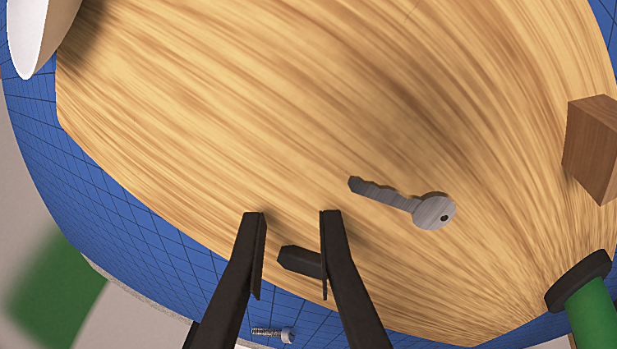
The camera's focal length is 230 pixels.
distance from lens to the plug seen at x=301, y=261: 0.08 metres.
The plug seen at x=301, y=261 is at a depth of 0.08 metres.
